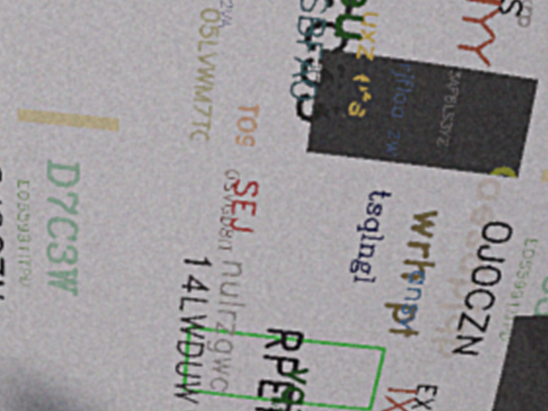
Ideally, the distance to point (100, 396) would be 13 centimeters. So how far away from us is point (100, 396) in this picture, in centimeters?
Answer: 11.6
